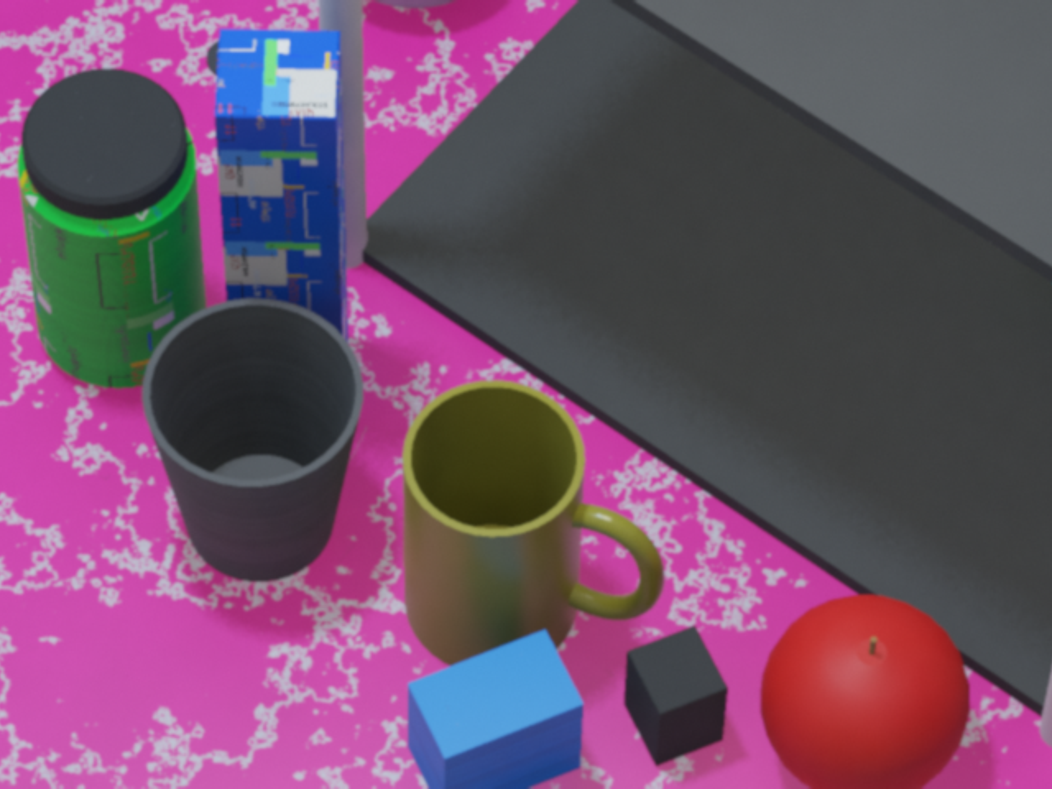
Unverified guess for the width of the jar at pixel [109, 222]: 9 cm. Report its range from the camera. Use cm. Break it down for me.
Actual size ≈ 6.9 cm
Opposite edges: (25, 235), (200, 220)
Size in pixels = √((200 - 25)² + (235 - 220)²) = 176 px
Focal length ≈ 5100 px
Depth = focal length · actual size / size in pixels = 5100 · 6.9 / 176 = 199.9 cm
